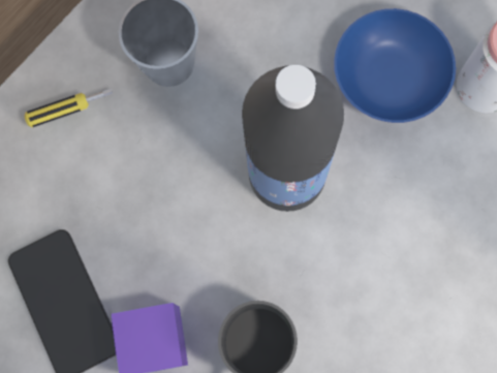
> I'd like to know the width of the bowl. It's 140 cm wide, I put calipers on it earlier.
That 140 cm doesn't fit this picture. I'd estimate 136 mm.
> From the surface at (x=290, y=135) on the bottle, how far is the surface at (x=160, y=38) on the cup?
346 mm.
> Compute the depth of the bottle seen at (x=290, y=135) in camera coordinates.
652 mm.
